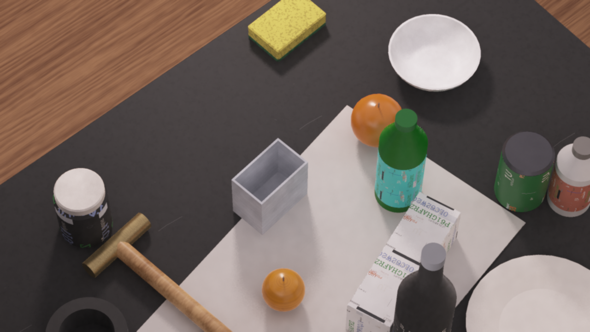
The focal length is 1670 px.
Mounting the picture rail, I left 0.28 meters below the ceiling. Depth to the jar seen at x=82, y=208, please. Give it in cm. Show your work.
True size ~ 7.3 cm
Edge pixels: (56, 213), (109, 202)
Size in pixels = sqrt((109 - 56)**2 + (213 - 202)**2) = 54 px
Depth = focal length * true size / size in pixels = 1670 * 7.3 / 54 = 225.8 cm
